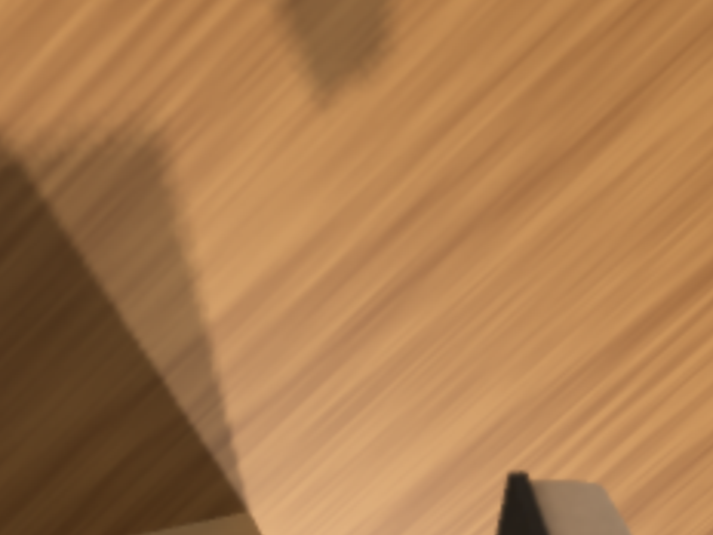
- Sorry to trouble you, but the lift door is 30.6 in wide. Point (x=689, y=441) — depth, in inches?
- 5.9 in.
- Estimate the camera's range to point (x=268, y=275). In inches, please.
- 4.7 in.
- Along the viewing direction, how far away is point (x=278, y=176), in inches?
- 4.5 in.
